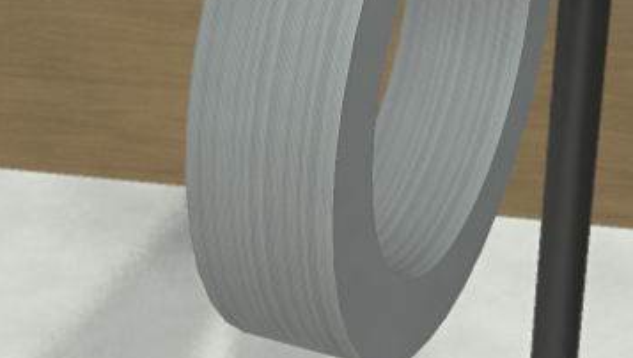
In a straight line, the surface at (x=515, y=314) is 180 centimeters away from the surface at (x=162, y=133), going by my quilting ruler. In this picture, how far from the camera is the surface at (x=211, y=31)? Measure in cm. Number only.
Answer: 29.7
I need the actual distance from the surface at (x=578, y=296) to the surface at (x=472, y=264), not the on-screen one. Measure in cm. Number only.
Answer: 6.9
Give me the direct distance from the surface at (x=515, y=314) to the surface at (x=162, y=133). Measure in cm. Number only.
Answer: 180
